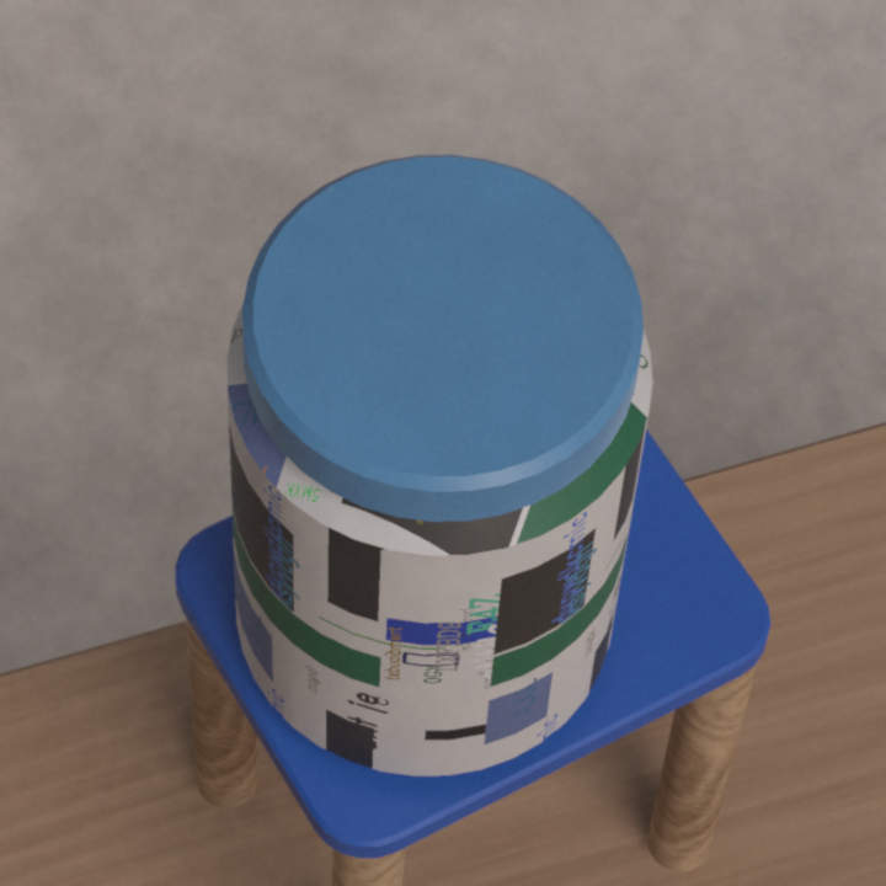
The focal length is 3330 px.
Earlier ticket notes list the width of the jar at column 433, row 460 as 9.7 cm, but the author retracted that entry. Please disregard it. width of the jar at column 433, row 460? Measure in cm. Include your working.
Depth ≈ 63.6 cm
Opposite edges: (230, 465), (639, 465)
Size in pixels = 639 - 230 = 409 px
True size = depth × size in pixels / focal length = 63.6 × 409 / 3330 = 7.8 cm
